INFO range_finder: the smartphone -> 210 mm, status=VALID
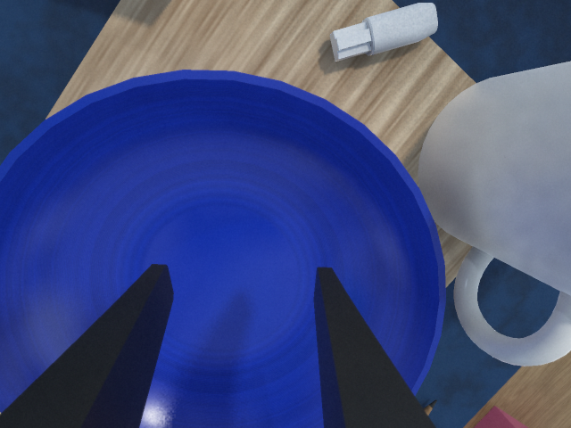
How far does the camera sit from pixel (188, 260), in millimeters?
173mm

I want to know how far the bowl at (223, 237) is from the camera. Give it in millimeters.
172mm

